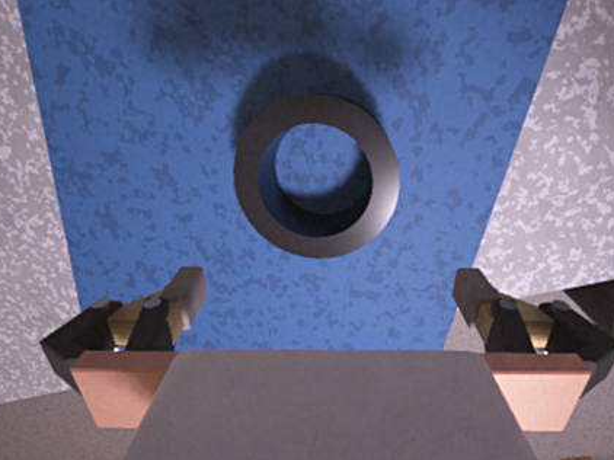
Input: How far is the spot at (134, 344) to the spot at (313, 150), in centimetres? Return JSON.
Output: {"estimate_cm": 20}
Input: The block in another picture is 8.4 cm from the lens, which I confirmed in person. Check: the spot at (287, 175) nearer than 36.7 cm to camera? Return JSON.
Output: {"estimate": true}
